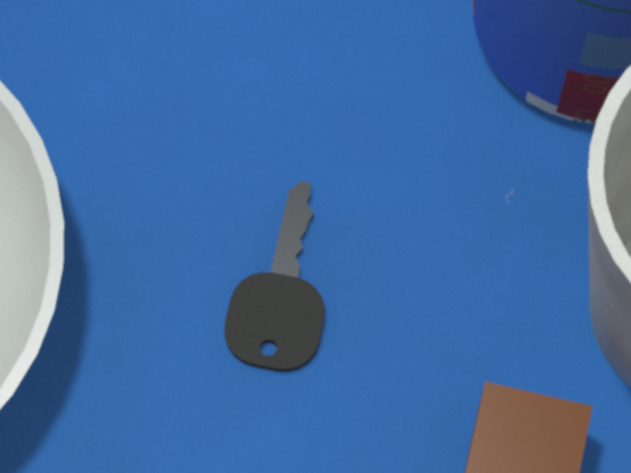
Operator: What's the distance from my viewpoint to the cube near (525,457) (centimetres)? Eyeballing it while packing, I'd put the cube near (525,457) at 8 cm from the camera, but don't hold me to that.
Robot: 48.2 cm
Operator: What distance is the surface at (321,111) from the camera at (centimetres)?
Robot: 53.5 cm
